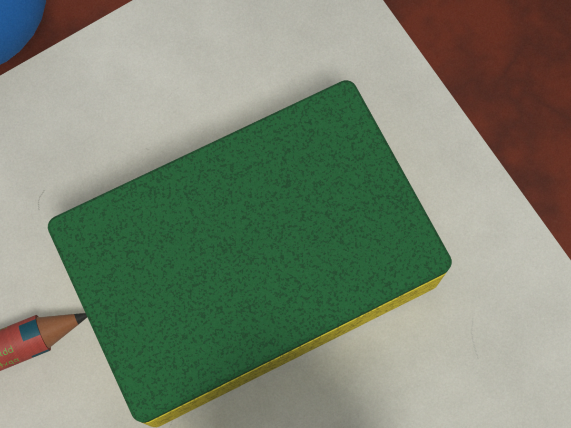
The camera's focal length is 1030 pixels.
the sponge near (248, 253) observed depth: 33.2 centimetres
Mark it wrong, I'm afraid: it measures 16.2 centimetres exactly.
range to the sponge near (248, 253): 16.2 centimetres
